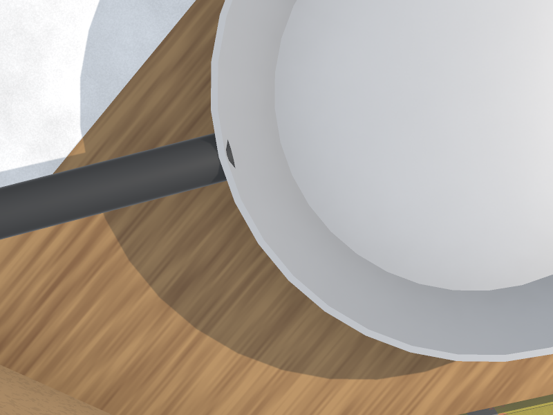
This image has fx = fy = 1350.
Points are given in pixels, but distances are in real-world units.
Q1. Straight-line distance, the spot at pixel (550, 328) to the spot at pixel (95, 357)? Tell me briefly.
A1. Looks like 213 mm.

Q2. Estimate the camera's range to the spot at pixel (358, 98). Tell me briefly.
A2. Estimated at 631 mm.

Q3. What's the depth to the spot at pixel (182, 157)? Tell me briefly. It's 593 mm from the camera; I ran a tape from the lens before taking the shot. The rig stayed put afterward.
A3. The camera is 593 mm from the spot at pixel (182, 157).

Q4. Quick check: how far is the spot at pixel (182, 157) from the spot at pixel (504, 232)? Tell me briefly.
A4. I get 158 mm.

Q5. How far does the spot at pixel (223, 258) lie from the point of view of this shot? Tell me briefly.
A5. 642 mm from the camera.

